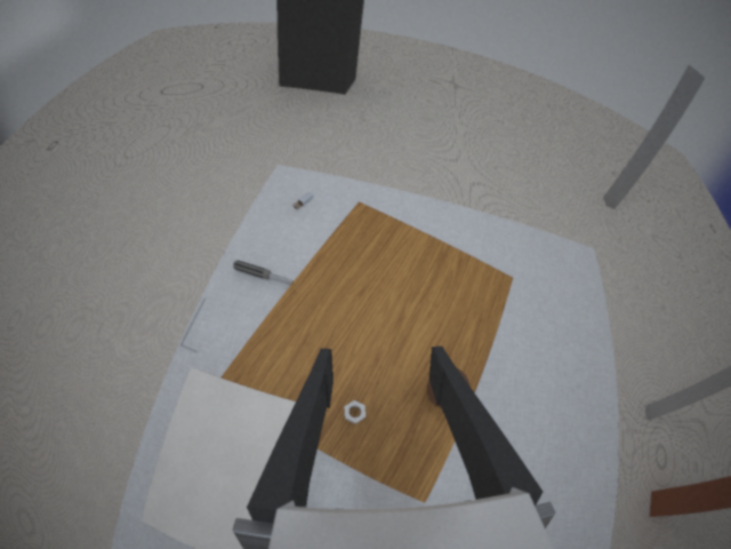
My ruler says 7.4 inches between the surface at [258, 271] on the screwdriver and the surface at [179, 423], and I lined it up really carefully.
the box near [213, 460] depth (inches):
9.5
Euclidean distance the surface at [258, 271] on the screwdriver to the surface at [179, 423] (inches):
7.4
